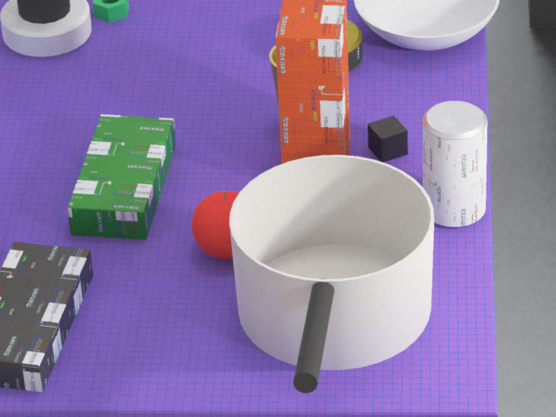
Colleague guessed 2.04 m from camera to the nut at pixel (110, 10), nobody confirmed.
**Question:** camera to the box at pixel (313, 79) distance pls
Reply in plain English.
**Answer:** Depth: 2.48 m.

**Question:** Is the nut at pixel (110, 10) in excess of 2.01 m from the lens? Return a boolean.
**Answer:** True

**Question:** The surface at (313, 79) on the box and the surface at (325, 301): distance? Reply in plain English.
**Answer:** Just about 0.33 m.

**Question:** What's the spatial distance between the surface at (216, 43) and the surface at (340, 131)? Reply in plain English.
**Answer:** Close to 0.33 m.

